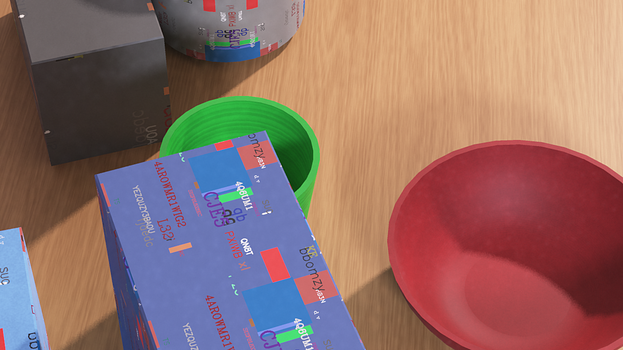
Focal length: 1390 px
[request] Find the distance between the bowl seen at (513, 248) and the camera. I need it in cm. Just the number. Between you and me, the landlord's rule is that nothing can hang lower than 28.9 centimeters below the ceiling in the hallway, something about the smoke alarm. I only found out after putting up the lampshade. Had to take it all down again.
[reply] 69.9
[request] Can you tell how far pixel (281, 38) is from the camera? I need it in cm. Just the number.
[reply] 78.2
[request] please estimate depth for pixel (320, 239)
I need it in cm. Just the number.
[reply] 70.6
